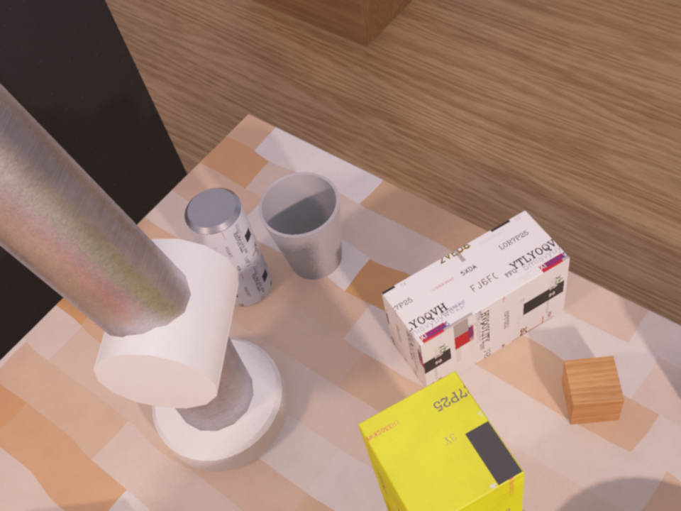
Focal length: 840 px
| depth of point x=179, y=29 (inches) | 90.9 |
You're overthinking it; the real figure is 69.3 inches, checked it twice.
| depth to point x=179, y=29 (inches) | 69.3 |
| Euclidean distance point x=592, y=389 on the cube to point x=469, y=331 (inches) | 3.4 |
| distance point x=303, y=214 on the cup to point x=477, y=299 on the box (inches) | 6.9 |
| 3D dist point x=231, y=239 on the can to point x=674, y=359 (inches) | 12.4 |
